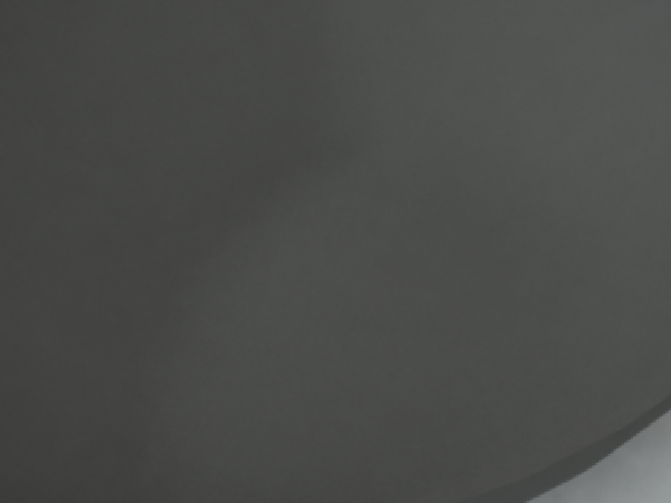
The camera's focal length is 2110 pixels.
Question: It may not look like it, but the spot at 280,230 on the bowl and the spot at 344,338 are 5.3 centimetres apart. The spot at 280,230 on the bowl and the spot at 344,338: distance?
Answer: It comes to 5.3 centimetres.

